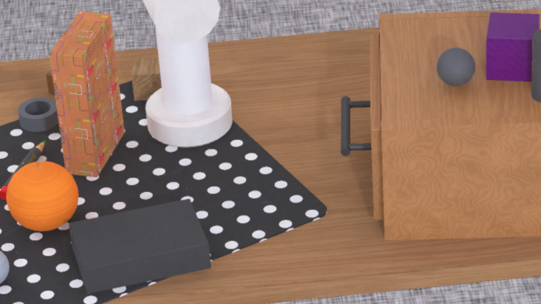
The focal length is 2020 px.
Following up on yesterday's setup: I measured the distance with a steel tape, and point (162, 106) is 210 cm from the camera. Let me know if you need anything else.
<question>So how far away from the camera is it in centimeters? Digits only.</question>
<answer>210</answer>
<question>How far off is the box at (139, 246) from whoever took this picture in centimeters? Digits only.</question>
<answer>190</answer>
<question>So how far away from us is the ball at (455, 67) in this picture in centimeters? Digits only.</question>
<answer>190</answer>
